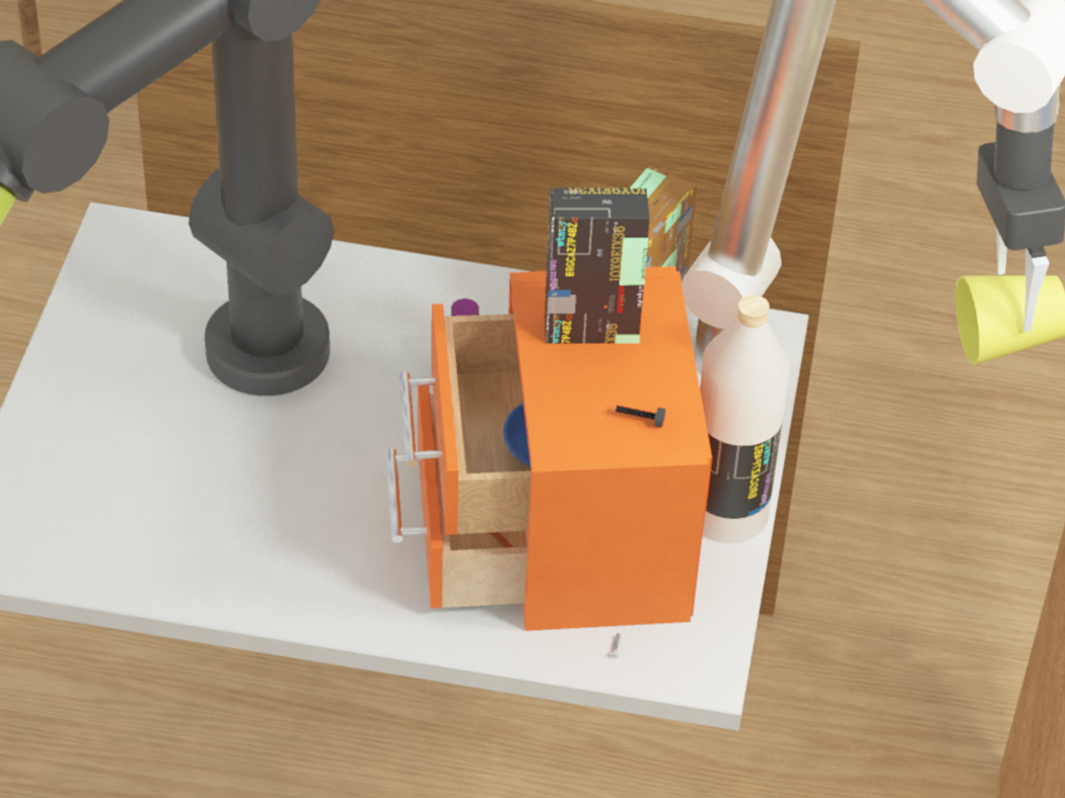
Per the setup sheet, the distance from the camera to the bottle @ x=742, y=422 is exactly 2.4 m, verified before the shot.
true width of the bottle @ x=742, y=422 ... 0.07 m
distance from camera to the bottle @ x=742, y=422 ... 2.4 m
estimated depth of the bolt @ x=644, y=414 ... 2.32 m
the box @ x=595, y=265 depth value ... 2.31 m
